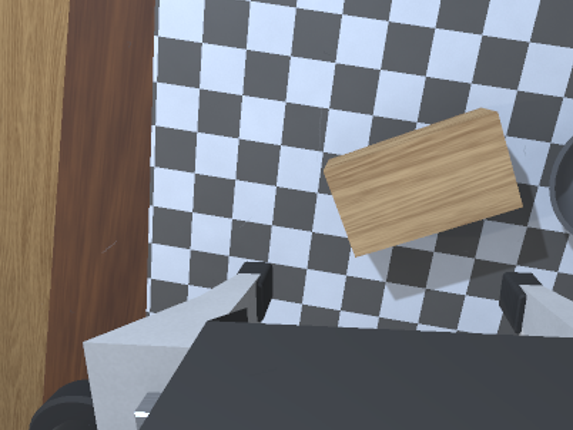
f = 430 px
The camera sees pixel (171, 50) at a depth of 10.1 inches.
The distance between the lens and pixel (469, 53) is 8.9 inches.
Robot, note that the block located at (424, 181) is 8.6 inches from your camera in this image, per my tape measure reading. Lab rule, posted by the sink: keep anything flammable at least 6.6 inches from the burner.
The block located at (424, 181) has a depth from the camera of 8.6 inches.
